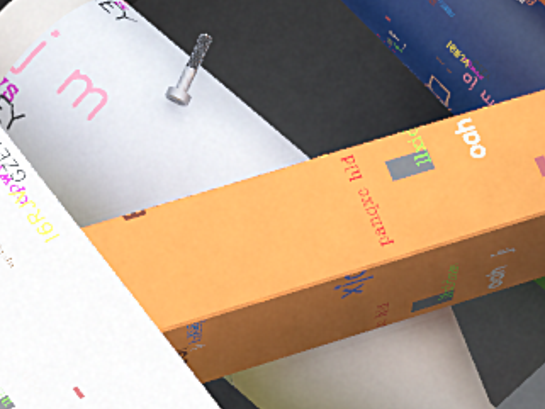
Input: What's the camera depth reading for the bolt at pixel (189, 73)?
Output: 999 mm
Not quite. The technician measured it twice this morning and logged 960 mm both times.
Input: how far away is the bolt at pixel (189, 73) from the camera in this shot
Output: 960 mm
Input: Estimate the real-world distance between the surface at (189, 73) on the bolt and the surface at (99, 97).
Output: 27 mm
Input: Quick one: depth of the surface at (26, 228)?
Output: 799 mm
